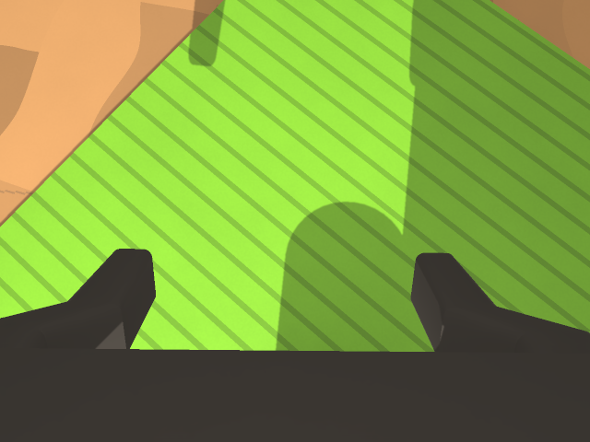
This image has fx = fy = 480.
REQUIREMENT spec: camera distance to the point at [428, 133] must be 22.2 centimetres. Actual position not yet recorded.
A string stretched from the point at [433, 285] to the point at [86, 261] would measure 11.5 centimetres.
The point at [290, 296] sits 15.9 centimetres from the camera.
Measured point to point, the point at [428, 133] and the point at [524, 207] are 4.1 centimetres apart.
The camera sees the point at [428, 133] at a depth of 17 centimetres.
